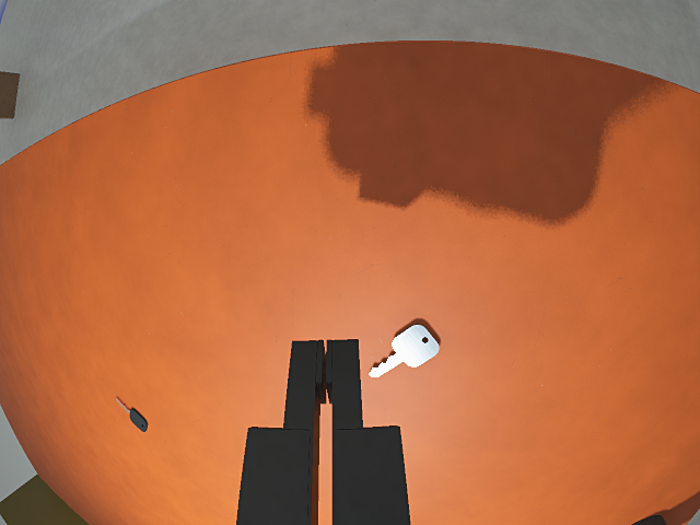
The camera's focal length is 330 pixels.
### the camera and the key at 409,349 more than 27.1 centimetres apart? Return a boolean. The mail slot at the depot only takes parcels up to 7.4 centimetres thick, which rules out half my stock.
false

